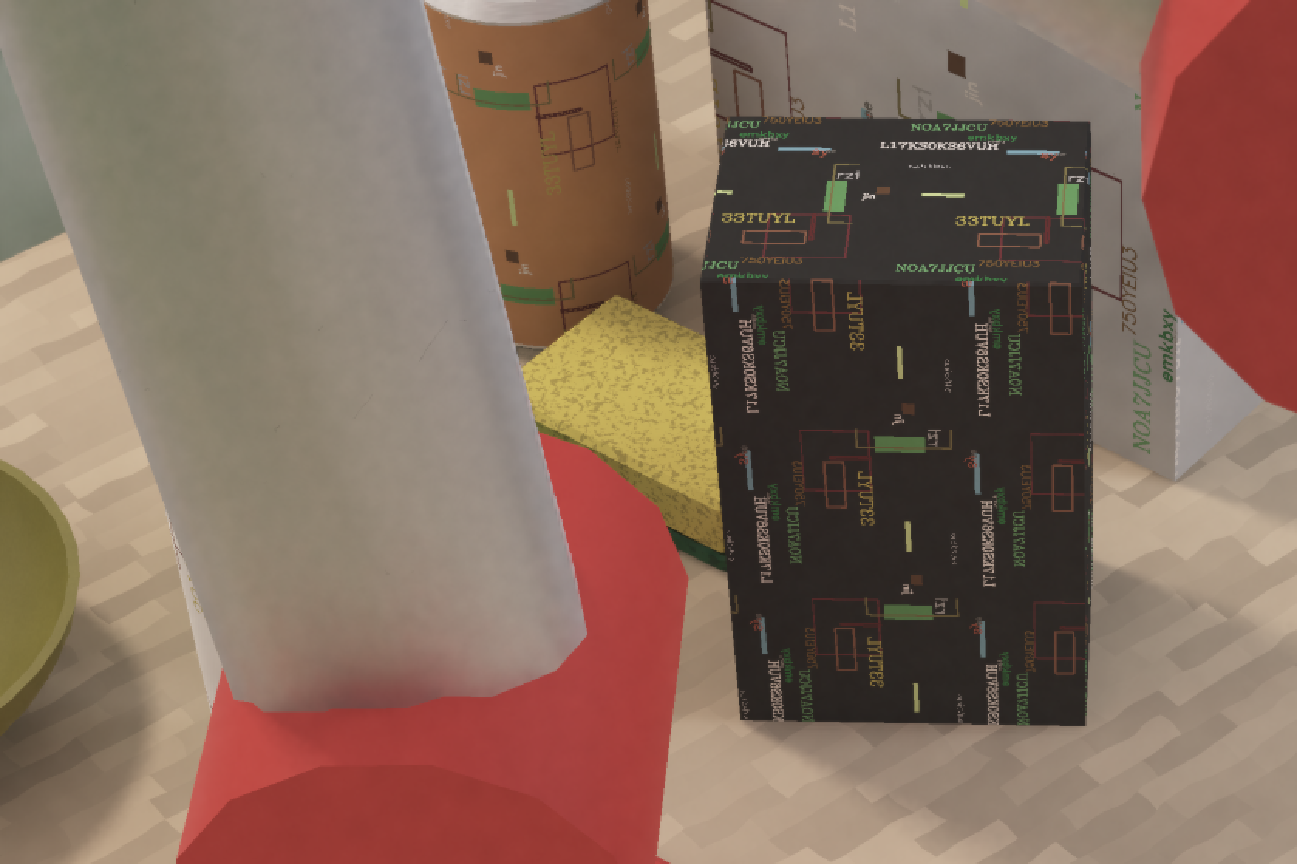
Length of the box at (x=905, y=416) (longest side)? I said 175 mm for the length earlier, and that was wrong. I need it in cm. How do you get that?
Distance ≈ 98.7 cm
Endpoints: (896, 119), (896, 722)
Span in the image = 722 − 119 = 603 px
Focal length ≈ 3870 px
Physical span = distance × span in the image / focal length = 98.7 × 603 / 3870 = 15.4 cm
